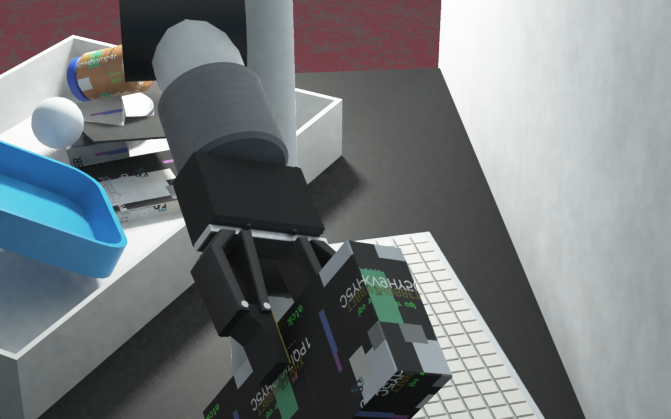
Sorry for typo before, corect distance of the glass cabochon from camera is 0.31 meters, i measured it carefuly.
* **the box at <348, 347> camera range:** 0.74 meters
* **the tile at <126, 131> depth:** 1.601 meters
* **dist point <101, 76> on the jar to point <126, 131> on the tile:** 0.098 meters
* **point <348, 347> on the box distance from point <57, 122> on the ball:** 0.892 meters
